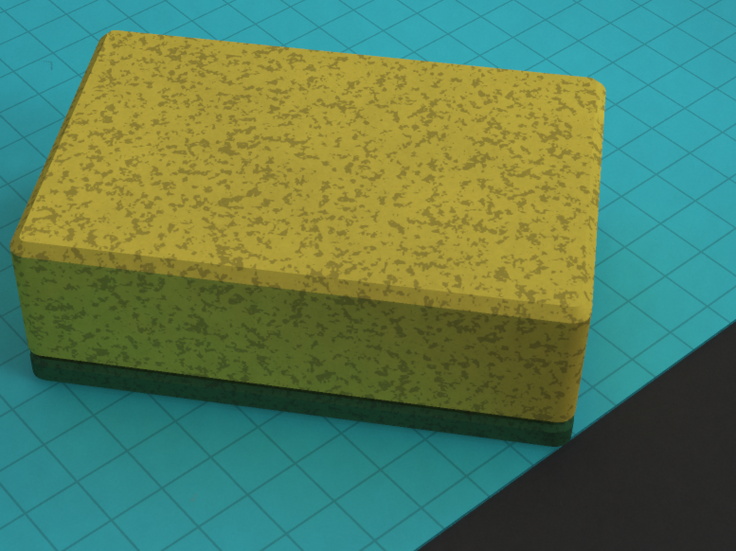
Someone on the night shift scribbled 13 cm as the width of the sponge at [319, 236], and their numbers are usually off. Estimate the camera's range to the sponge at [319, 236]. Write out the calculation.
Actual size: about 10.2 cm
Endpoints: (33, 192), (594, 265)
Size in the image = sqrt((594 - 33)^2 + (265 - 192)^2) = 566 px
Focal length: about 1620 px
Distance from the camera = focal length * actual size / size in the image = 1620 * 10.2 / 566 = 29.2 cm
